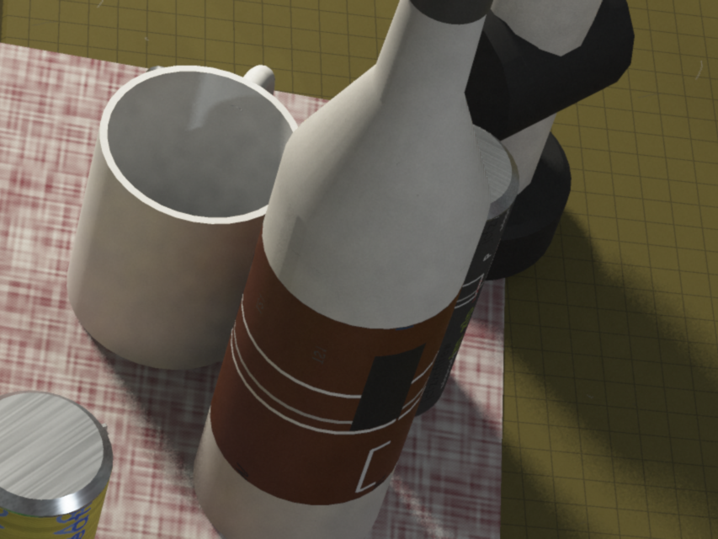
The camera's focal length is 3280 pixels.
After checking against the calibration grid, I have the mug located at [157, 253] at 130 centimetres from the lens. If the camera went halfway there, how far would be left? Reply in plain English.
It works out to 65 centimetres.
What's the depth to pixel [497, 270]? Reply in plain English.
141.1 centimetres from the camera.
